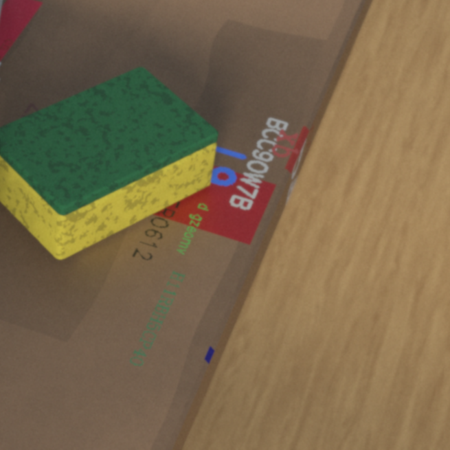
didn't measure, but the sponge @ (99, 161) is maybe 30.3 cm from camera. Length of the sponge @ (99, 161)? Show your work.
Distance ≈ 63.4 cm
Opposite edges: (5, 206), (194, 111)
Apparent size = √((194 - 5)² + (206 - 111)²) = 212 px
Focal length ≈ 1420 px
Actual size = distance × apparent size / focal length = 63.4 × 212 / 1420 = 9.5 cm
